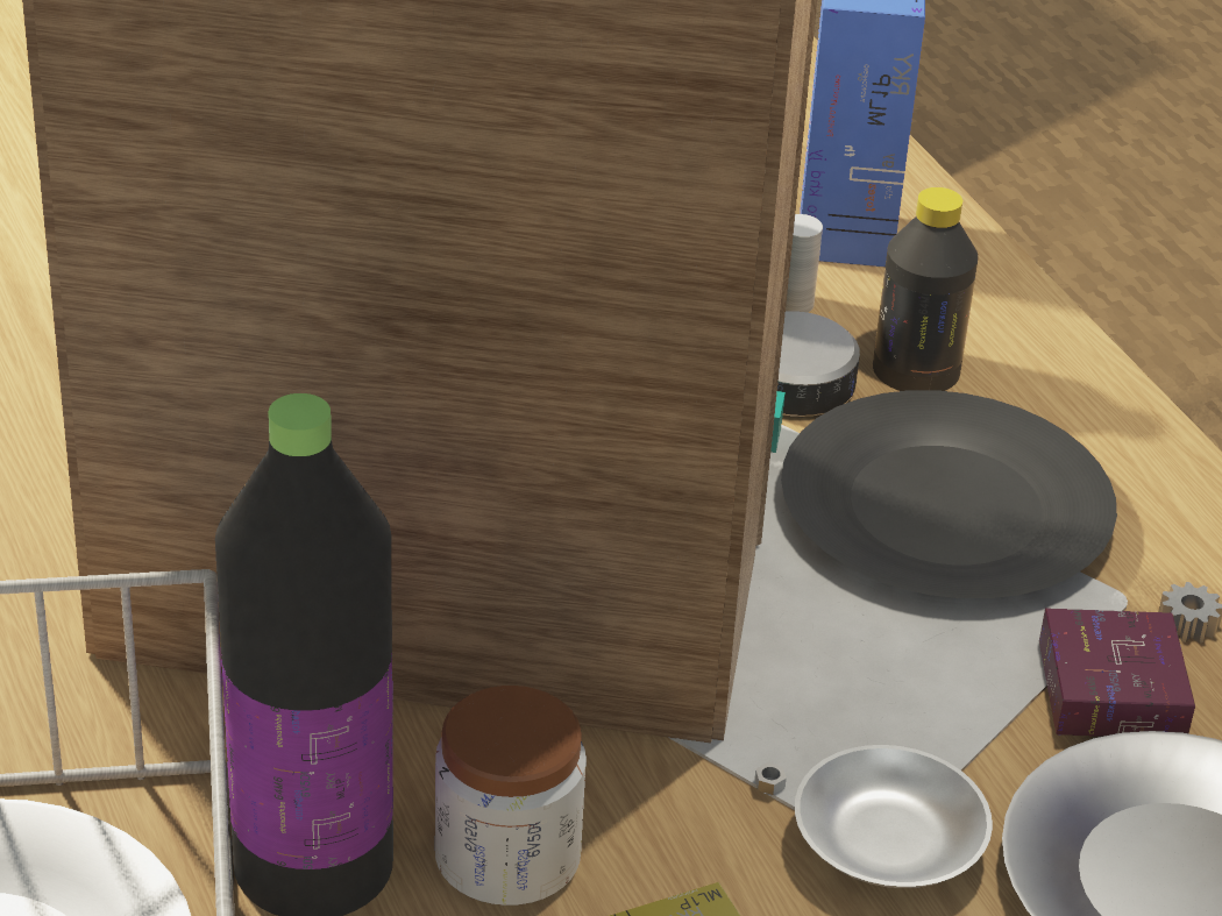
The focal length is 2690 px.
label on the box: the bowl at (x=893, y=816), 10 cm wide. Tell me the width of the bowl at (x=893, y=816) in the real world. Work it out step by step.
Real span = 10.0 cm, as given
There's nothing to calculate: the width is 10.0 cm.
